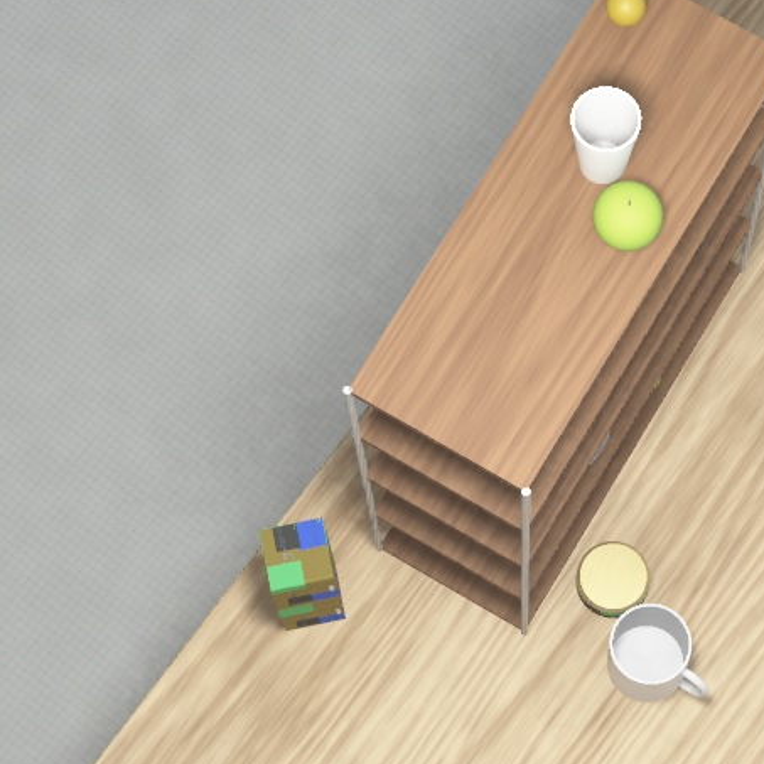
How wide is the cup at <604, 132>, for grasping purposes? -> around 6 cm
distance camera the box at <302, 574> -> around 298 cm
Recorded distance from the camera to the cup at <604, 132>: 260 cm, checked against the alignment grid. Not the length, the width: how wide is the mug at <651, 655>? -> around 10 cm
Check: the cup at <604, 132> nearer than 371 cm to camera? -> yes
